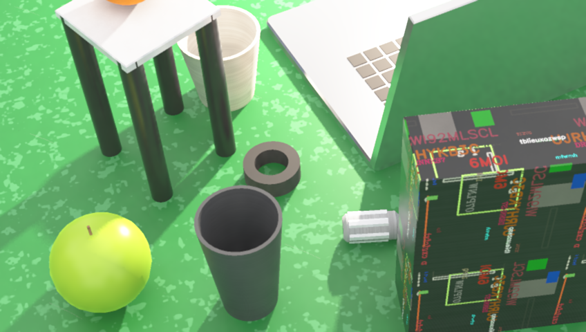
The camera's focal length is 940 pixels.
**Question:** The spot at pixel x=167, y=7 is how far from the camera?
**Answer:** 0.786 meters

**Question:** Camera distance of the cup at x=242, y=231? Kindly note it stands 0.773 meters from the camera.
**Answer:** 0.773 meters

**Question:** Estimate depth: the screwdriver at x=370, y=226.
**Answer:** 0.813 meters

